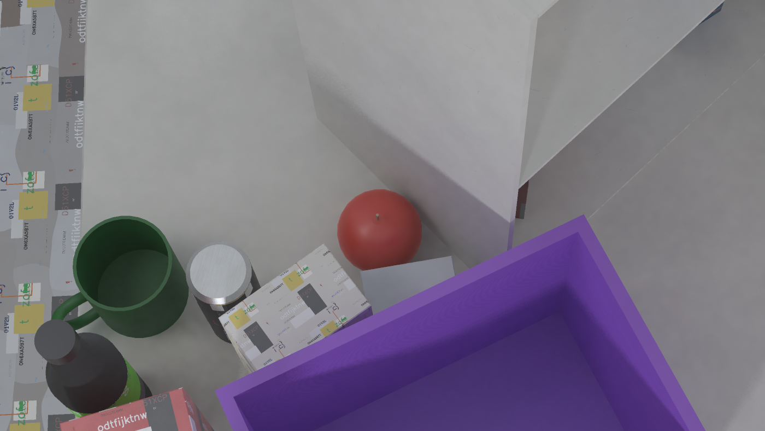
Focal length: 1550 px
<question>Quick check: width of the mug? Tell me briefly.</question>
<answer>10.8 centimeters</answer>
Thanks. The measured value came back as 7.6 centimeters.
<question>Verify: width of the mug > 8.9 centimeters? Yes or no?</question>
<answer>No</answer>
